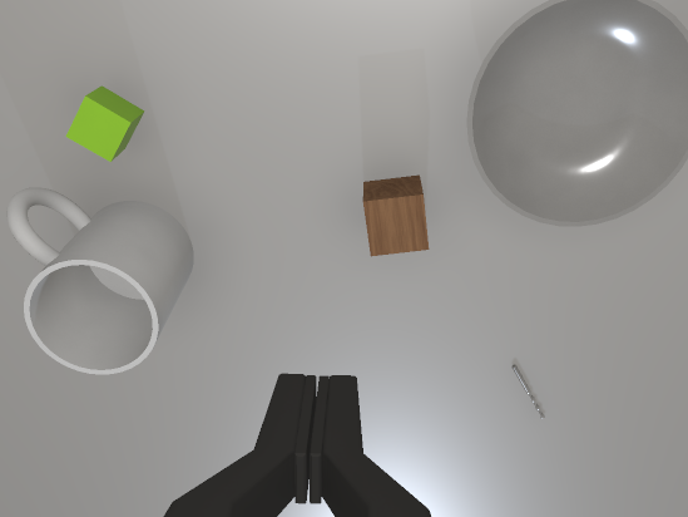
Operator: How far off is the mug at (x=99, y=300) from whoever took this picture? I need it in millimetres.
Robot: 452
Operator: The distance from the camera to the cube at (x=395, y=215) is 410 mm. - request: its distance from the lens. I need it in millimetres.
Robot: 410
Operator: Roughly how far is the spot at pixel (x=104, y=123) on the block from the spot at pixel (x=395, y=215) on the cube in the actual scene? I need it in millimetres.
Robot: 168
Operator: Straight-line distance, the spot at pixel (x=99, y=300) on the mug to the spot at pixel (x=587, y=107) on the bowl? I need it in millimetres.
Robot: 319
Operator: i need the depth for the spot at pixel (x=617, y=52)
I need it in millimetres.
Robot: 396
